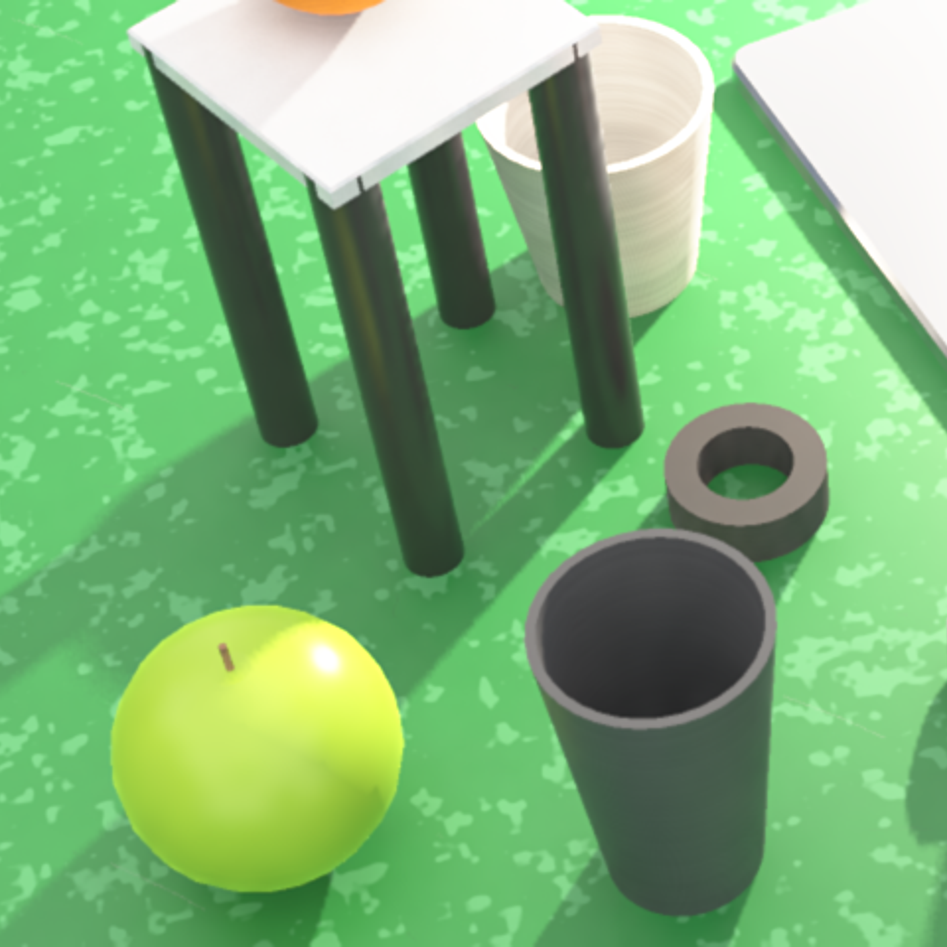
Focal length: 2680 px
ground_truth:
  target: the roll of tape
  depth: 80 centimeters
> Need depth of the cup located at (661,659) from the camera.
69.4 centimeters from the camera.
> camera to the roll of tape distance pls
You said it's 80 centimeters.
